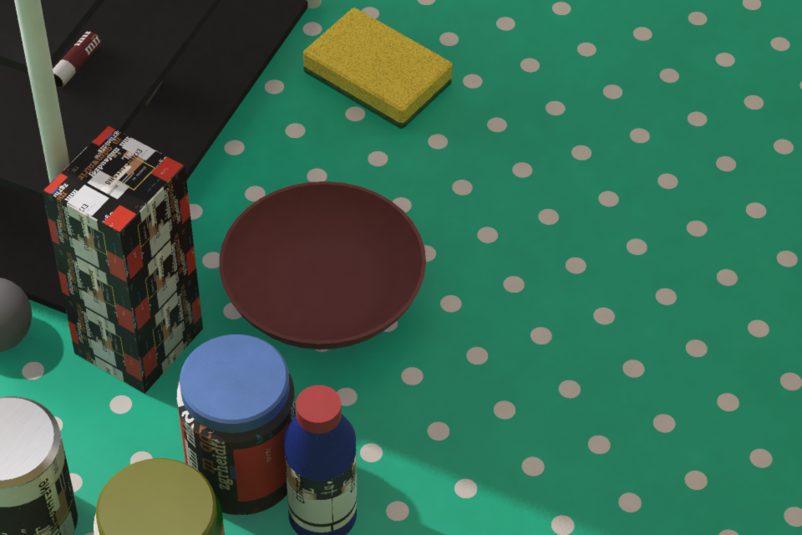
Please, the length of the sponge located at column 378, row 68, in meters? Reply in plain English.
The span of the sponge located at column 378, row 68 along its longest direction is 0.1 meters.
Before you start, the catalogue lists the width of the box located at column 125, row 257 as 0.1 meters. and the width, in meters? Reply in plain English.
Width-wise, the box located at column 125, row 257 comes in at 0.1 meters.
